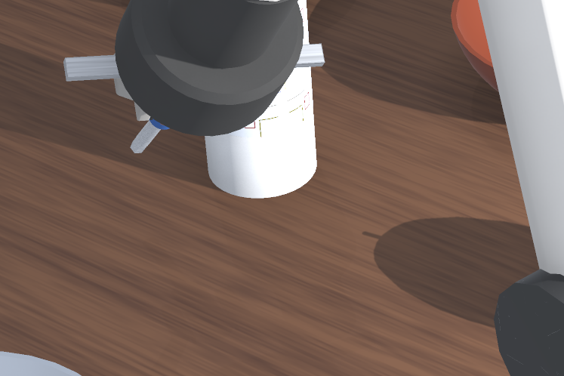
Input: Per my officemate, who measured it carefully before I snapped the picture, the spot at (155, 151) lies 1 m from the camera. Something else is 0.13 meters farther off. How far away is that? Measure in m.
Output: 1.13 meters
